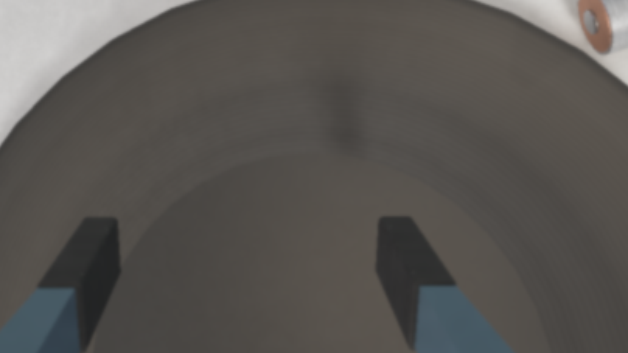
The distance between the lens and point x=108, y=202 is 20 centimetres.
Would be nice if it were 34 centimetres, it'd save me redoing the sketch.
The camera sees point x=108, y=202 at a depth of 20 centimetres.
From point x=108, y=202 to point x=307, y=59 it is 8 centimetres.
